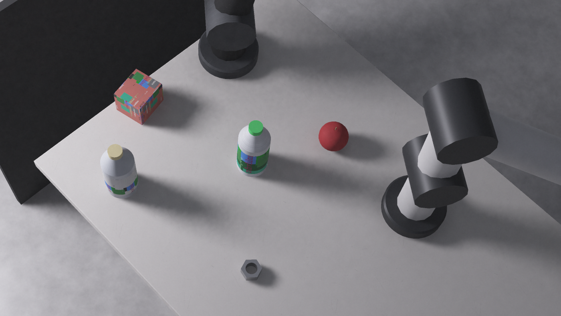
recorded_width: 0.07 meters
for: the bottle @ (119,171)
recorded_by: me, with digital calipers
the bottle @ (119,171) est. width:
0.07 meters
